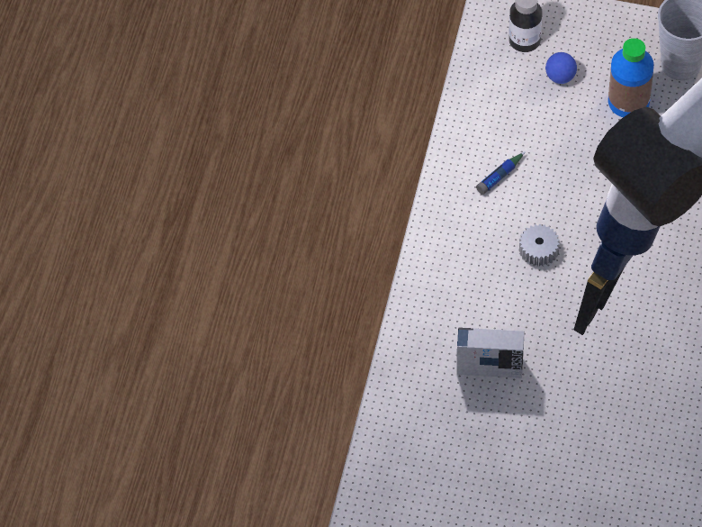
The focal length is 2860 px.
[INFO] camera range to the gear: 374 cm
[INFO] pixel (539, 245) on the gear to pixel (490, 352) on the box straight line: 20 cm
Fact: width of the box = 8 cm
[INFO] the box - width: 8 cm
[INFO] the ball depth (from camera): 377 cm
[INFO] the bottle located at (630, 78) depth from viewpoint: 371 cm
